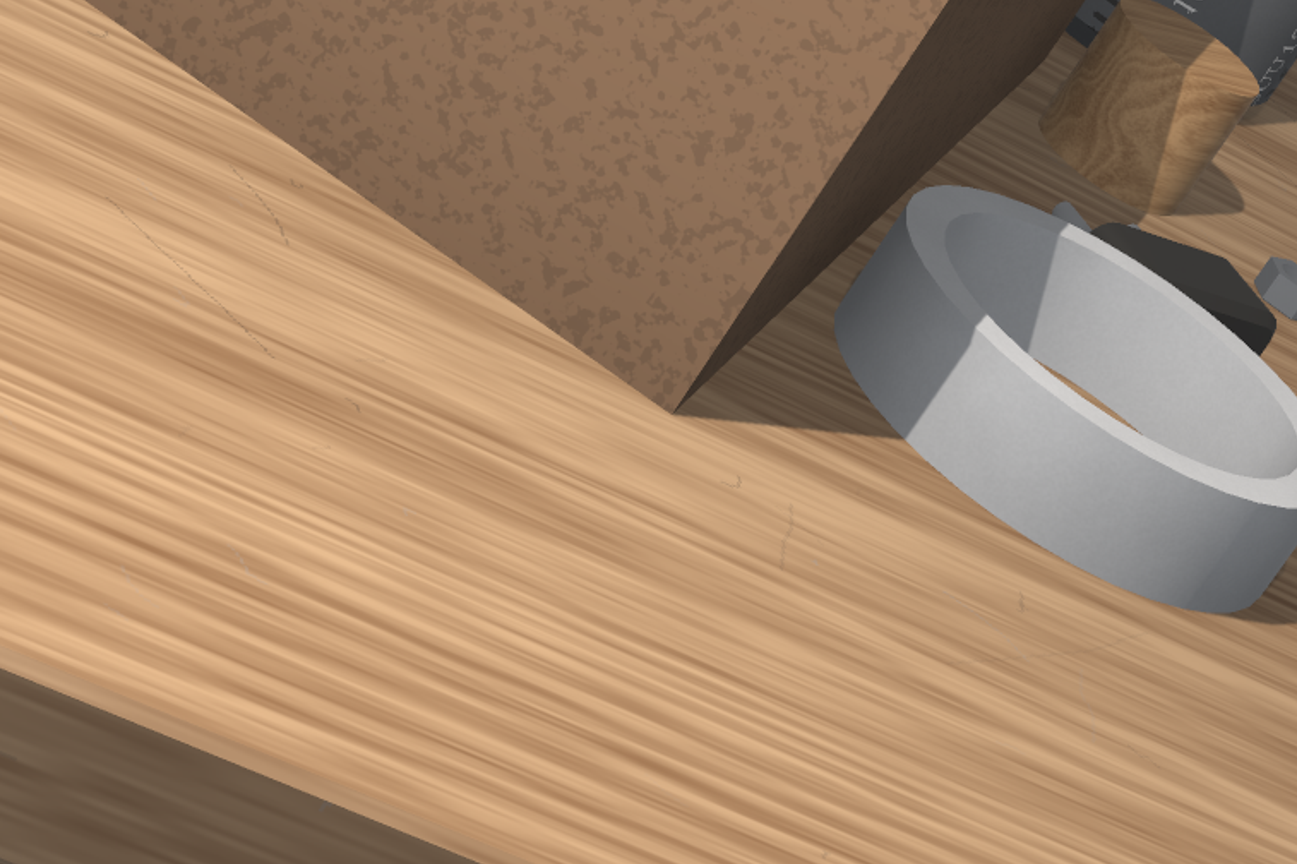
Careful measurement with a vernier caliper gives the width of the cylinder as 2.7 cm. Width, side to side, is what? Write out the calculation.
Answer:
Physical size = 2.7 cm (given)
No estimate is needed, so the answer is 2.7 cm.
